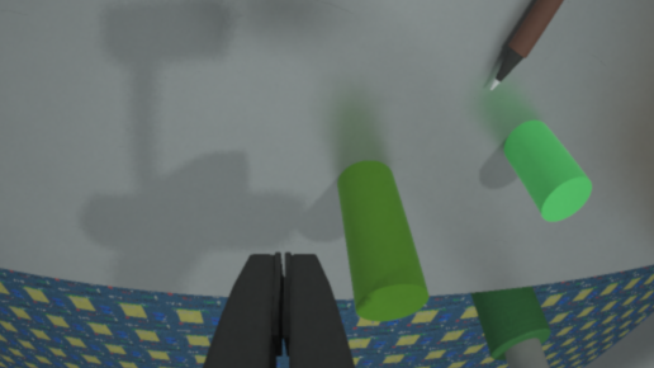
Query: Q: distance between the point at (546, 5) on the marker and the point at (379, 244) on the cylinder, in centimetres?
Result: 14.4
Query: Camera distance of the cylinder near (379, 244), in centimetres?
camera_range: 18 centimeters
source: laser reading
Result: 18
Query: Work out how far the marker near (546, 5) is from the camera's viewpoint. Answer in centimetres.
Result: 15.4
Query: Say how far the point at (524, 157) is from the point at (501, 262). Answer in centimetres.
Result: 15.1
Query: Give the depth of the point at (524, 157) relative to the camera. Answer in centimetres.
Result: 20.6
